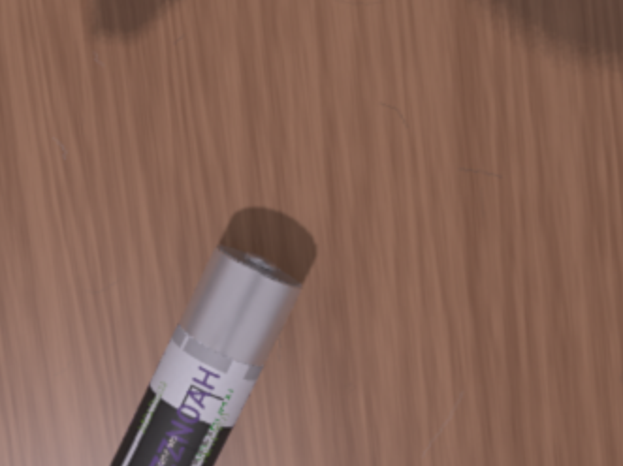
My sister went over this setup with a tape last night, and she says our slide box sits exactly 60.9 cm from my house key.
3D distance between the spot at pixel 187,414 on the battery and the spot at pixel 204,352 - 1.2 cm.
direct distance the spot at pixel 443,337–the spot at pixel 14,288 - 8.6 cm.
